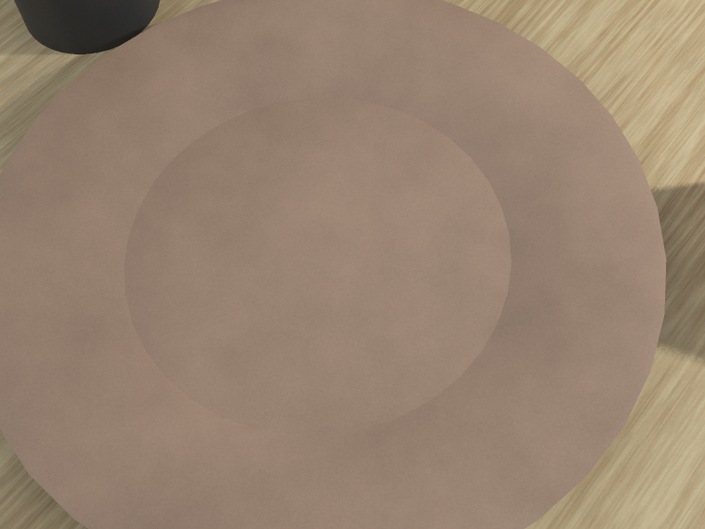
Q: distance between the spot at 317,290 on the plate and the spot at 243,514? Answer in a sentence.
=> My estimate is 0.083 meters.
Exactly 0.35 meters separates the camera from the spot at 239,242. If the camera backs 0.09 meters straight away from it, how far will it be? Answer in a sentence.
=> That comes to 0.44 meters.
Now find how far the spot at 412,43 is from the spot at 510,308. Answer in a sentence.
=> I get 0.12 meters.
